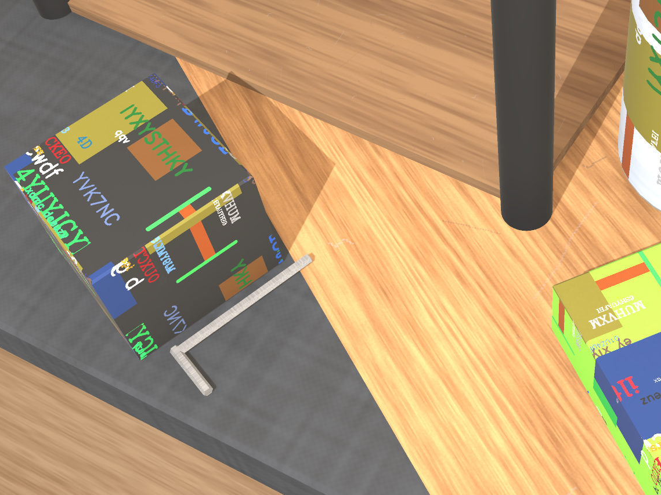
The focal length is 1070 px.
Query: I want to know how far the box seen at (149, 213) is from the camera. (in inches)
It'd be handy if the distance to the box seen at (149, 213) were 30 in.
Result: 13.6
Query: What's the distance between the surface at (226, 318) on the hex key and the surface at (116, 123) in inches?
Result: 3.1
